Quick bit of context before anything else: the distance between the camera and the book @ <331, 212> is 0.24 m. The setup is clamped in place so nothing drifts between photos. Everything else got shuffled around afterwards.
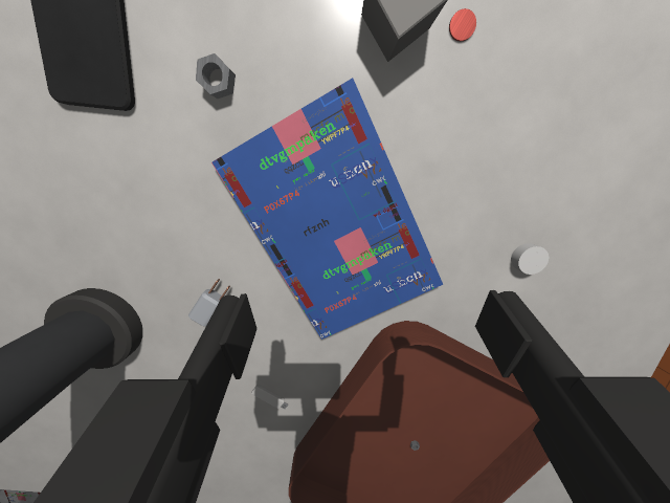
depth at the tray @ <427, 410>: 0.318 m
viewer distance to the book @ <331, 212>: 0.24 m
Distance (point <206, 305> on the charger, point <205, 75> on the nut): 0.208 m
